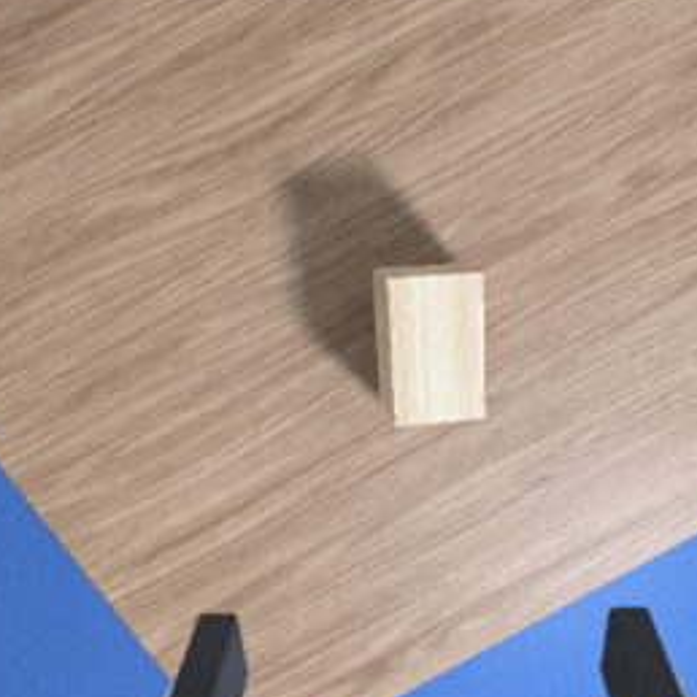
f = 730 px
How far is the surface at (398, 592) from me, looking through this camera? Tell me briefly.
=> 39cm or so.
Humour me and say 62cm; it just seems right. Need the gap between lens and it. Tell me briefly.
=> About 39cm from the camera.
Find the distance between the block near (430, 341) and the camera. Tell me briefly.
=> Roughly 32.1cm from the viewpoint.
